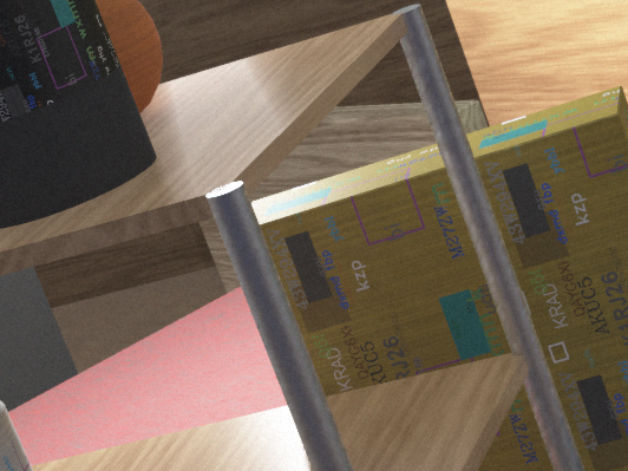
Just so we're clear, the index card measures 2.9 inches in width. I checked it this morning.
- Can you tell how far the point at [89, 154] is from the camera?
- 33.8 inches
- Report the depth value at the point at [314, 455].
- 32 inches
